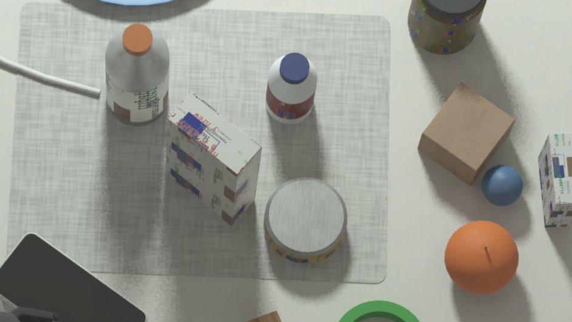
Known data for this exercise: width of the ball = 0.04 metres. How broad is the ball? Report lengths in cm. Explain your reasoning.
Real size ≈ 4.0 cm (from the question)
There's nothing to calculate: the width is 4.0 cm.
